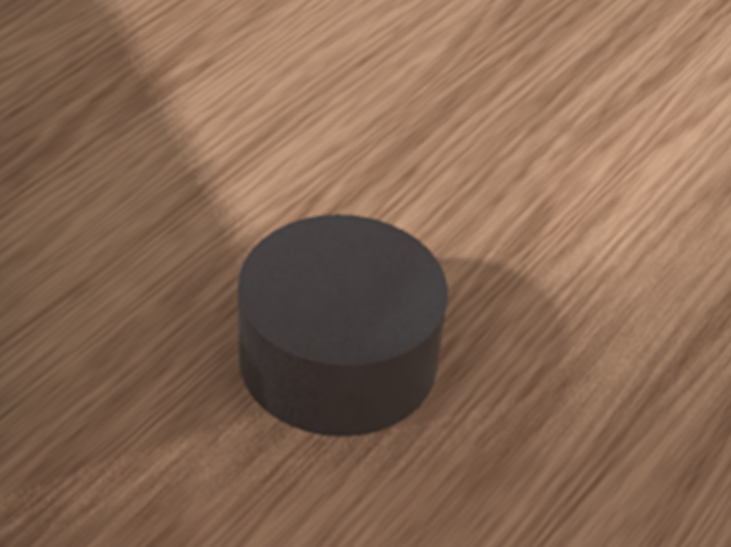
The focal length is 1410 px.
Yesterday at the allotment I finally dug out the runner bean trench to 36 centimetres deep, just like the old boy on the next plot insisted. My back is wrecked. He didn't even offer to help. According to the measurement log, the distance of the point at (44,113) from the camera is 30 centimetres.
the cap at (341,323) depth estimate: 24 centimetres.
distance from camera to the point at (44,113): 30 centimetres.
